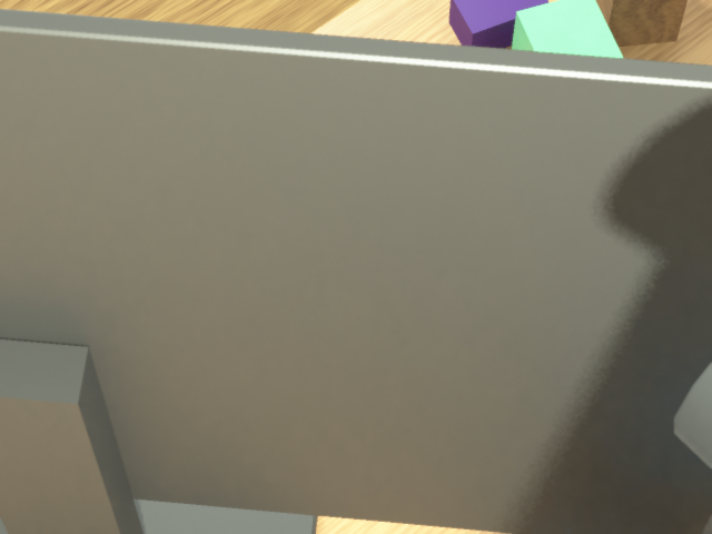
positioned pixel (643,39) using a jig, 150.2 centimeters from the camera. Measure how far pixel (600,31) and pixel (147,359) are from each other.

I get 59.2 centimeters.

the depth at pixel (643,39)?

From what you told me, 150.2 centimeters.

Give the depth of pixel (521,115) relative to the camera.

That's 73.2 centimeters.

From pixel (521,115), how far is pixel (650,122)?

It comes to 5.2 centimeters.

